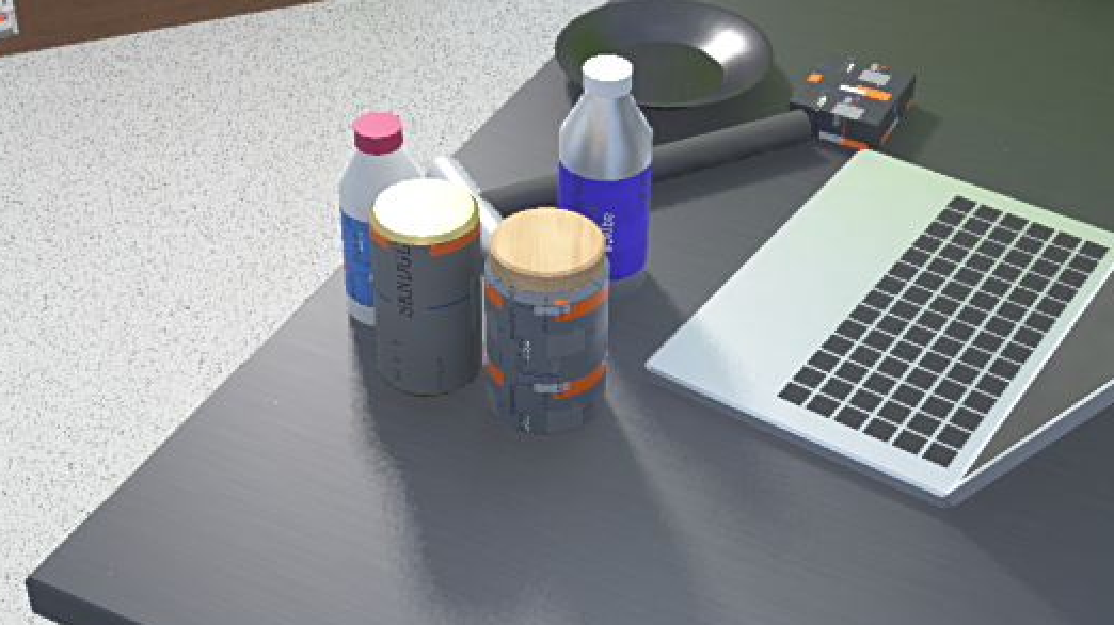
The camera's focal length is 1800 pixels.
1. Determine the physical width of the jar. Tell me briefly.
Measured across, the jar comes to 0.07 meters.
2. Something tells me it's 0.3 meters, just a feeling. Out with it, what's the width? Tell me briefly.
Width-wise, the jar comes in at 0.07 meters.
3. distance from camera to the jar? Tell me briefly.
The scene depth at the jar is 1.024 meters.
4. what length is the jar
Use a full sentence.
The true length of the jar, not its pixel size, is 0.134 meters.
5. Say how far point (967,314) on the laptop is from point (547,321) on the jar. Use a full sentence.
Taking depth into account, point (967,314) on the laptop and point (547,321) on the jar are 0.302 meters apart.
